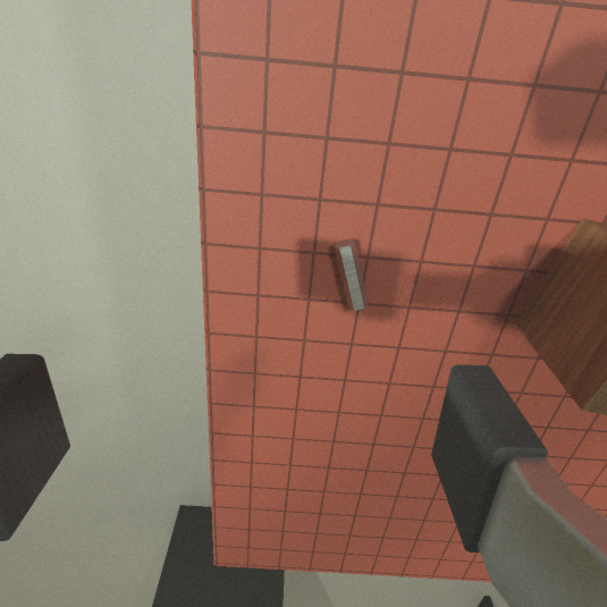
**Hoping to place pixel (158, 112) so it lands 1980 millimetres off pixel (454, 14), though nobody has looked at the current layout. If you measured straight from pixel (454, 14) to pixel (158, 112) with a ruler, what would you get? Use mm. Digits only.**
1042

